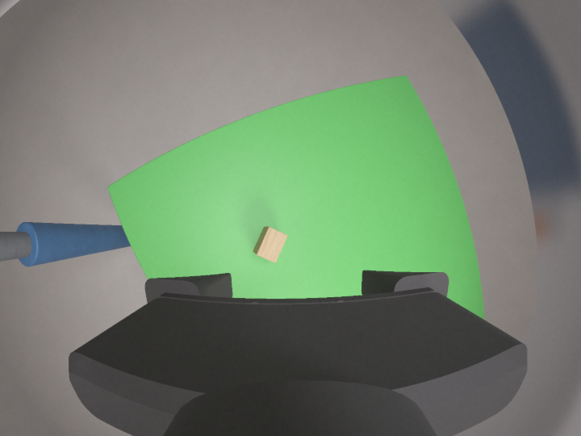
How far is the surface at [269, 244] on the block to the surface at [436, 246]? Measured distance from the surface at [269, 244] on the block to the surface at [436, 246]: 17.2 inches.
As the crow flies, the surface at [269, 244] on the block to the surface at [436, 246] is 17.2 inches.

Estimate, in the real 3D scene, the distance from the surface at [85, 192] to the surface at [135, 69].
The vector from the surface at [85, 192] to the surface at [135, 69] has a length of 34.5 inches.

